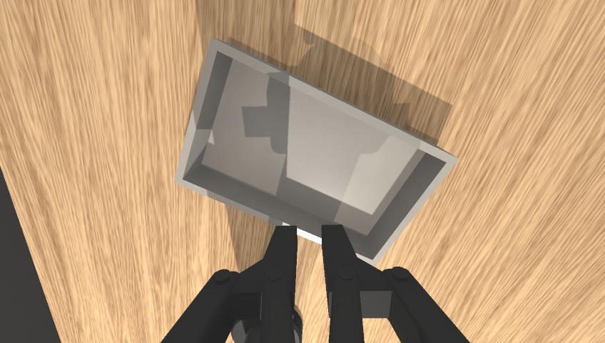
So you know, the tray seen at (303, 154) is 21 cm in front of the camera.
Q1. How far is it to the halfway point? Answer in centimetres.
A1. 10.5 cm

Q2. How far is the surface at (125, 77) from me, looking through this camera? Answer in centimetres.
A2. 19.9 cm

